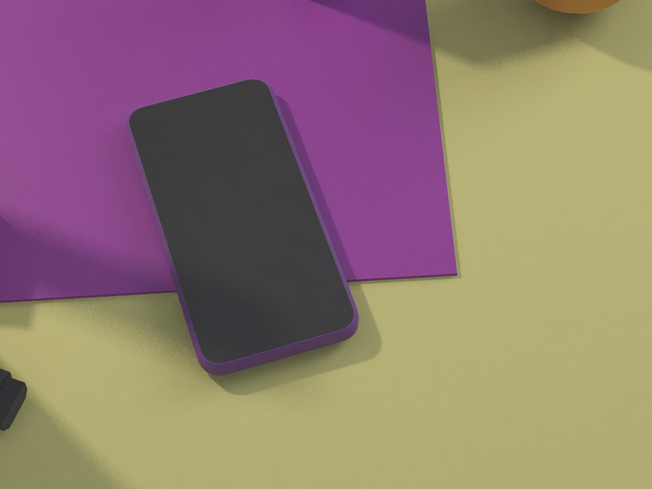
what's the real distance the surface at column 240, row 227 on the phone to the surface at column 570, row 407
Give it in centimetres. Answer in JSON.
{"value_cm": 15.7}
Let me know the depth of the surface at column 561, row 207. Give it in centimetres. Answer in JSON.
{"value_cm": 71.6}
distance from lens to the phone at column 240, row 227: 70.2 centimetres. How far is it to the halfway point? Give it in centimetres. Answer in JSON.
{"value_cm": 35.1}
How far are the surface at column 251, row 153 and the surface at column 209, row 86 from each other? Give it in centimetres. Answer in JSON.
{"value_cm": 4.9}
